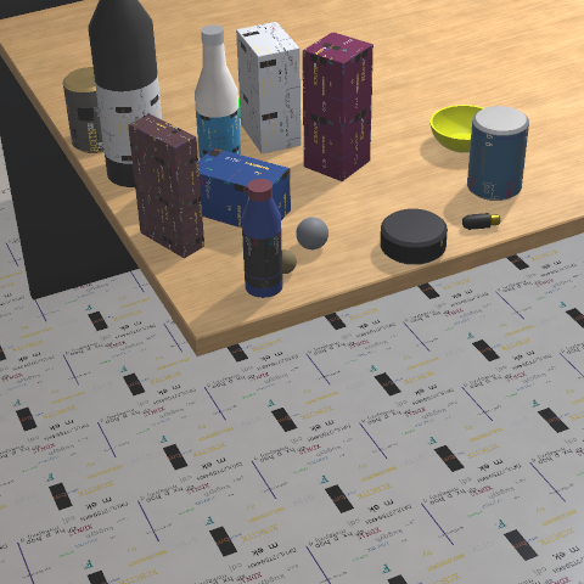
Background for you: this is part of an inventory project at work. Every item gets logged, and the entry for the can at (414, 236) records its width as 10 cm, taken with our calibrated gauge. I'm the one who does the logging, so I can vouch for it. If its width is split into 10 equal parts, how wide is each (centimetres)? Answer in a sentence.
It works out to 1 cm.
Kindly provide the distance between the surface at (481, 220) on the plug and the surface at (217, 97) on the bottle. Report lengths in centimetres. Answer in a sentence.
In the real scene, the surface at (481, 220) on the plug and the surface at (217, 97) on the bottle are separated by 48 cm, point to point.
